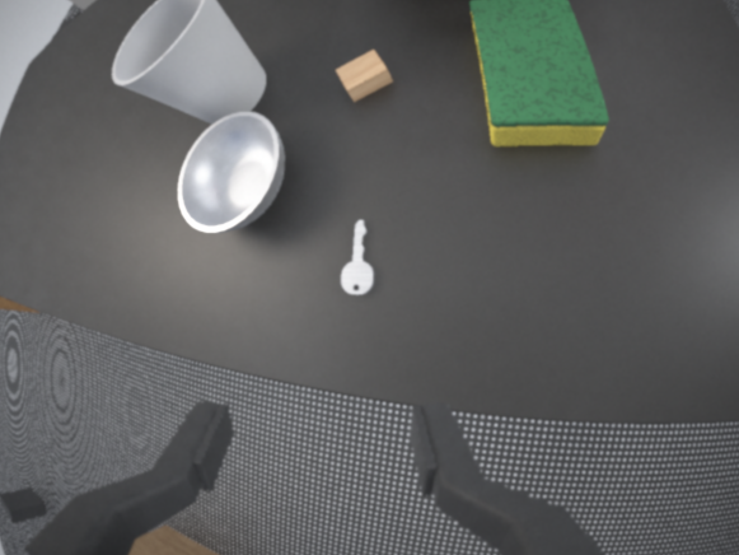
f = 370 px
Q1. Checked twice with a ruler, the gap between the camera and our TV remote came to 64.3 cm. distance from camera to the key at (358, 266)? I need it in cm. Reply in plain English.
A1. It's about 21.3 cm away.

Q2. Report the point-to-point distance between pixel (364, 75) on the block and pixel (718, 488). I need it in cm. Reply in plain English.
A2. About 123.1 cm apart.

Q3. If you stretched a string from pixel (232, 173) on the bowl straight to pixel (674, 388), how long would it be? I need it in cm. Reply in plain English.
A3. They're about 32 cm apart.

